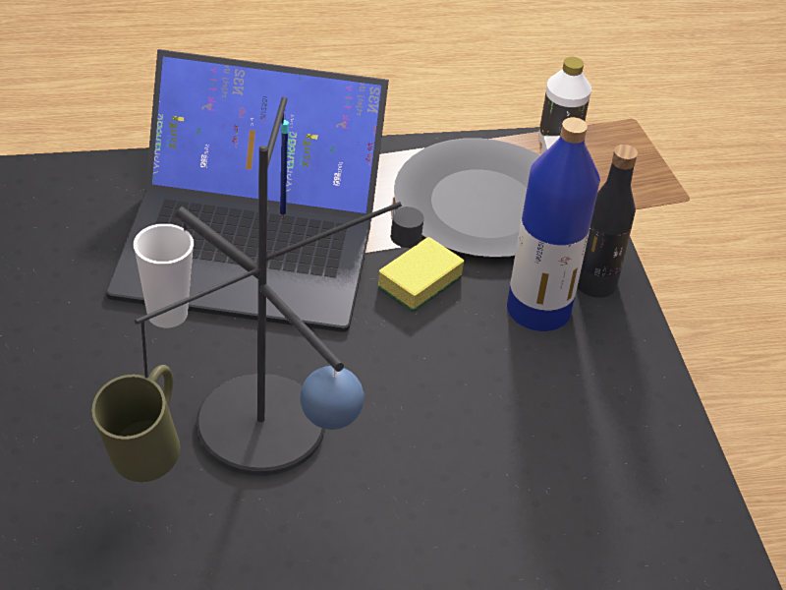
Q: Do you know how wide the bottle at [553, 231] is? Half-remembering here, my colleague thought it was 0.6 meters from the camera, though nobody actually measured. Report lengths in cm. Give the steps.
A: Distance from the camera ≈ 182.8 cm
Edges: (522, 216), (589, 231)
Size in pixels = √((589 − 522)² + (231 − 216)²) = 69 px
Focal length ≈ 1440 px
True size = distance from the camera × size in pixels / focal length = 182.8 × 69 / 1440 = 8.8 cm
